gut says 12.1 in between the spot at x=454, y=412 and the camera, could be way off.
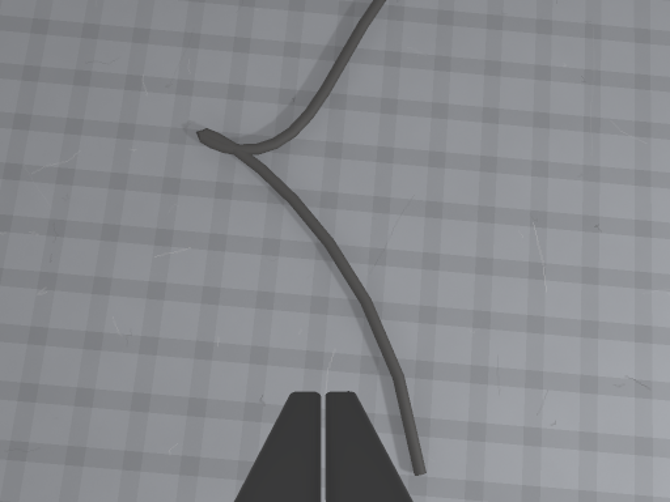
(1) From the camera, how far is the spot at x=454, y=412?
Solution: approx. 12.2 in
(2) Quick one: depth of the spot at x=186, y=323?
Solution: approx. 12.4 in
